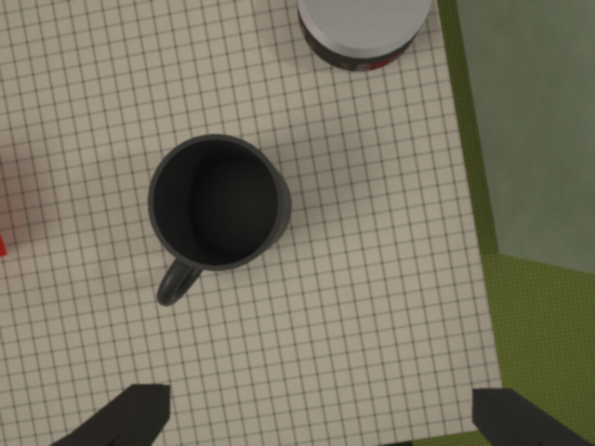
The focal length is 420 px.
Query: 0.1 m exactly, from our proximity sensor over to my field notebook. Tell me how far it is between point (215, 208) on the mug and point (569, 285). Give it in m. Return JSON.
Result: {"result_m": 1.09}
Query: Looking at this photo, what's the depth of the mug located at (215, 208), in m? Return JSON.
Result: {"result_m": 0.3}
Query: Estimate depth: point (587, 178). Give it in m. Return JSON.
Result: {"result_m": 0.69}
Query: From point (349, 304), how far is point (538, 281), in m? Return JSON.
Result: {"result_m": 0.97}
